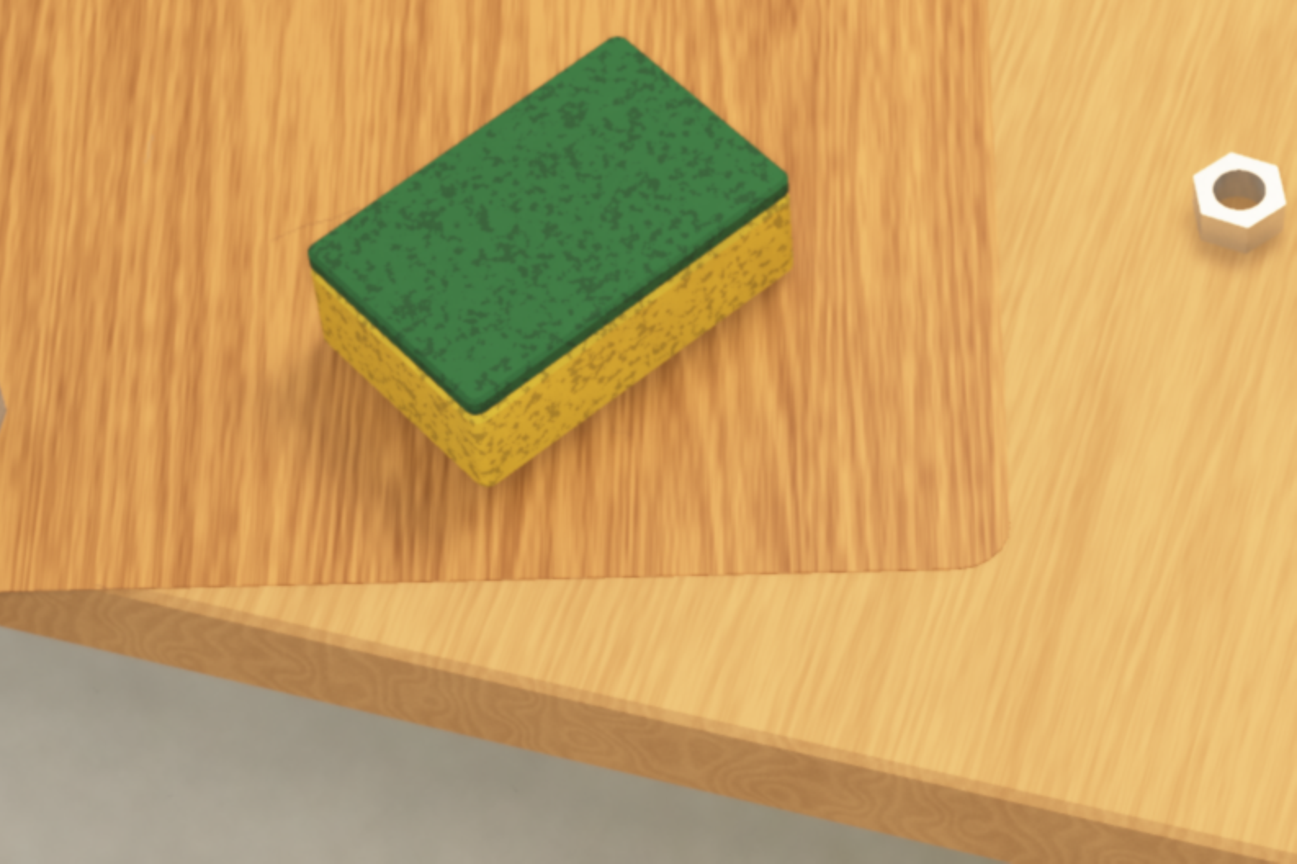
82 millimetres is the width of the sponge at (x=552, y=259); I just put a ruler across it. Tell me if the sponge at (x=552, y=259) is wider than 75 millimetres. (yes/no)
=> Yes
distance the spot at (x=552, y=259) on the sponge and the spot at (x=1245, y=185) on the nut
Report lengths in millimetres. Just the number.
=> 199
